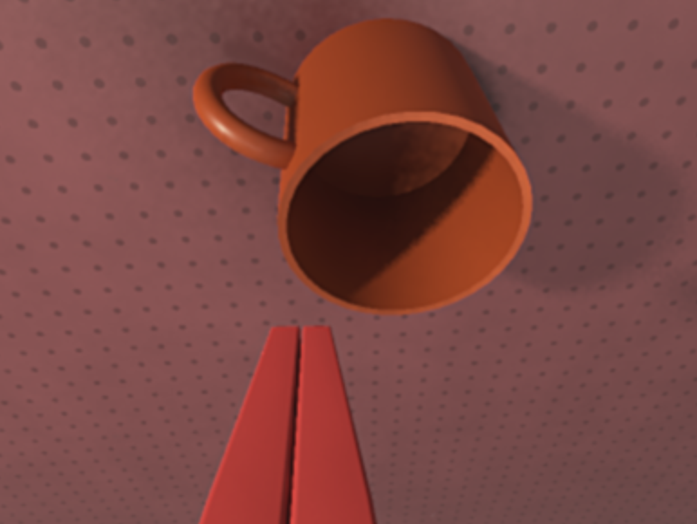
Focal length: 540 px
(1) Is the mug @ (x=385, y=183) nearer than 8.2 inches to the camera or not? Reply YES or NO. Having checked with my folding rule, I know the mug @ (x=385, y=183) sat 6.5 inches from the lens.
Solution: YES.
